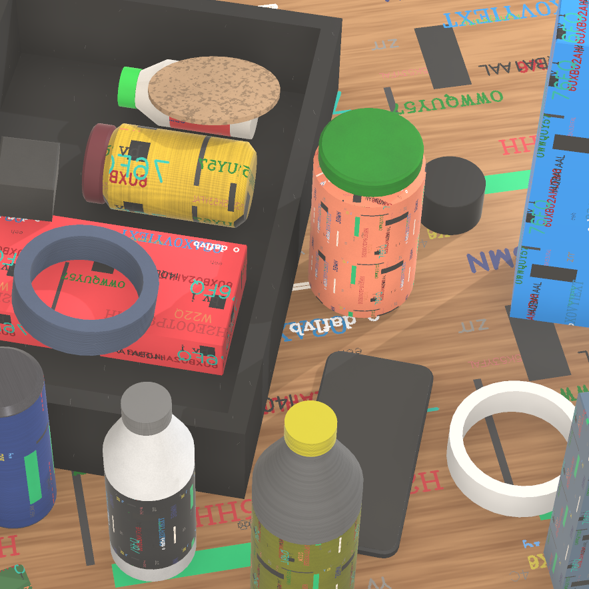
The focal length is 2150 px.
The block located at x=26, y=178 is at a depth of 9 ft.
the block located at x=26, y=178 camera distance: 9 ft
